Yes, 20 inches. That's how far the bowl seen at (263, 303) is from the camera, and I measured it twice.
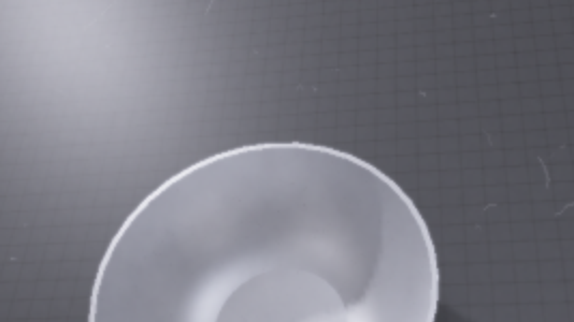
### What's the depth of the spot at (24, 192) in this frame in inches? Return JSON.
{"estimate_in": 23.5}

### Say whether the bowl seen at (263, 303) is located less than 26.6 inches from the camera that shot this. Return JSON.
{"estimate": true}

